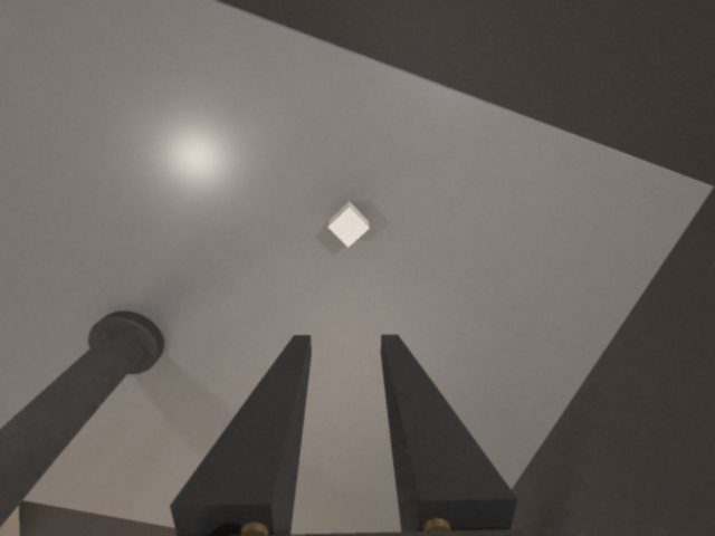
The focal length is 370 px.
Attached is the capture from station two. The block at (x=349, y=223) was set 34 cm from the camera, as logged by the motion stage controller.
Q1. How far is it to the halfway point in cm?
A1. 17

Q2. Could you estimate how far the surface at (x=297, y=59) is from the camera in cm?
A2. 31.4

